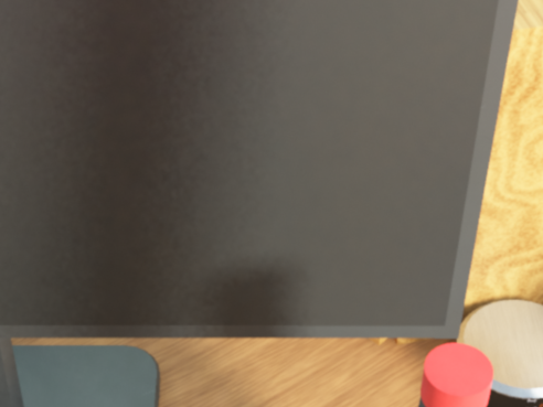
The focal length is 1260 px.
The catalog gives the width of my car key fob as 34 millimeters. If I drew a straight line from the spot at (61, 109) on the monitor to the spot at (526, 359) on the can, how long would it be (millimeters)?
362
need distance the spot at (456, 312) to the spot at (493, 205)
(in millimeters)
117
